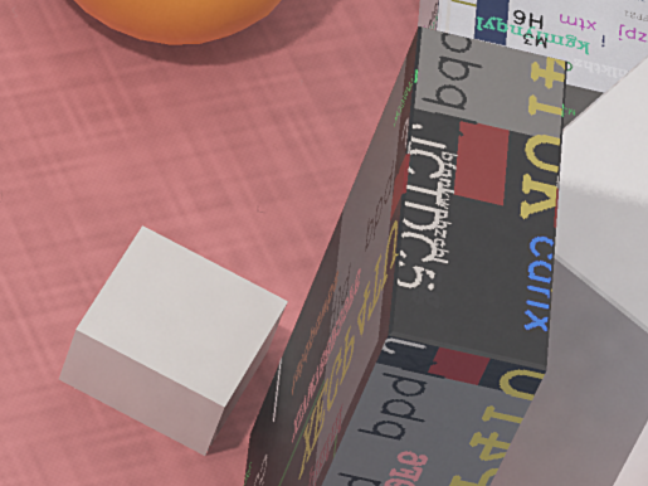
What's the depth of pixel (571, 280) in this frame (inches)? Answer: 41.9
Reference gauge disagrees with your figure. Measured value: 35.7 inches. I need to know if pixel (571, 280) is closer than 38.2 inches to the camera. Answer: Yes.
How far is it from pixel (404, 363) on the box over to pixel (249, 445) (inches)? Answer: 6
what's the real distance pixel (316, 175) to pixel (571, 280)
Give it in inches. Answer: 4.7
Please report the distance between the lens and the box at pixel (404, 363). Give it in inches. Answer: 31.9
